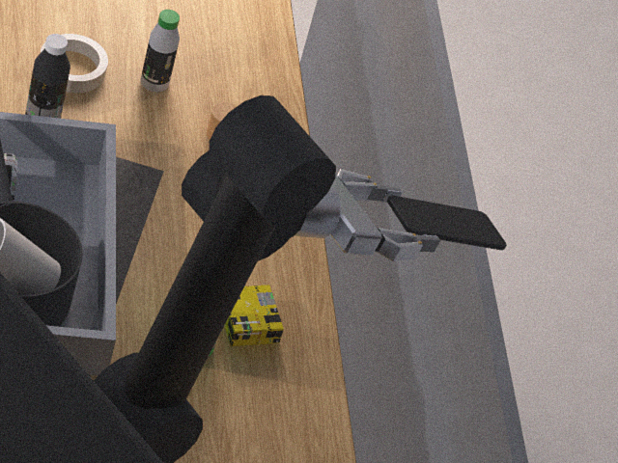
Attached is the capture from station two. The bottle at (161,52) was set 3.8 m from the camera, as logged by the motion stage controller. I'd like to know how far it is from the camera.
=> 3.8 m.
